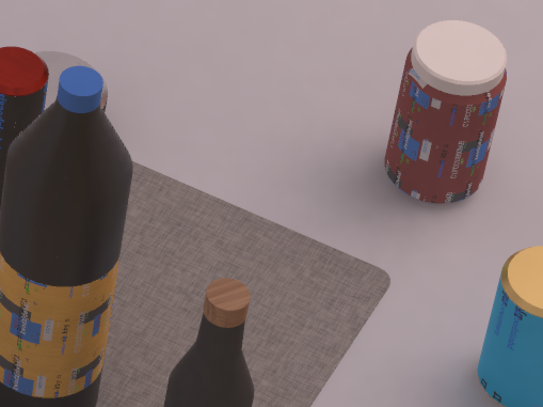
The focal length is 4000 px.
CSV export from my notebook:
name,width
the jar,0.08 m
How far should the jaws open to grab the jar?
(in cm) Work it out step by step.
Real span = 8.0 cm, as given
So the width is 8.0 cm.
